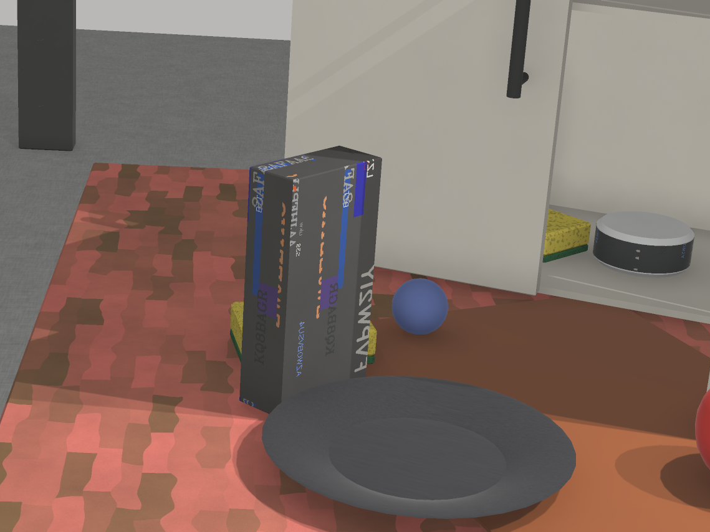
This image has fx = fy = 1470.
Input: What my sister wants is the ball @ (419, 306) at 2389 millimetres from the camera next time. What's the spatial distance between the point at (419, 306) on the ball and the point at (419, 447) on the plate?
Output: 185 millimetres.
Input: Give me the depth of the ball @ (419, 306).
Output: 1097 millimetres.
